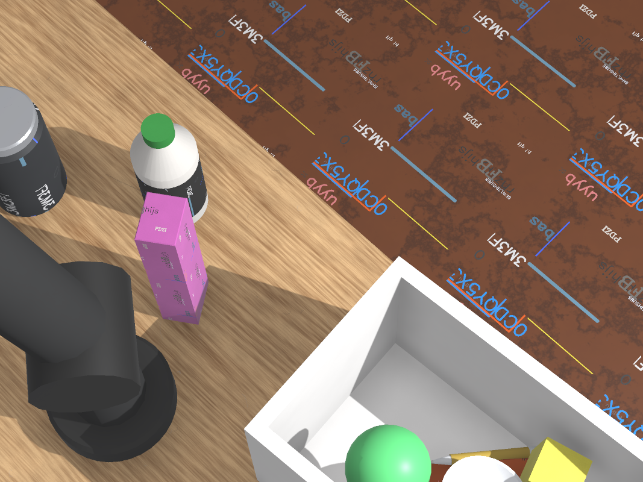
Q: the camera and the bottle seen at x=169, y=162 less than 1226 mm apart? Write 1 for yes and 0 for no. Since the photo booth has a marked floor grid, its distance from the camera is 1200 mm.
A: 1
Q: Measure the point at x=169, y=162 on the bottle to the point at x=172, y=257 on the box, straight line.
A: 118 mm
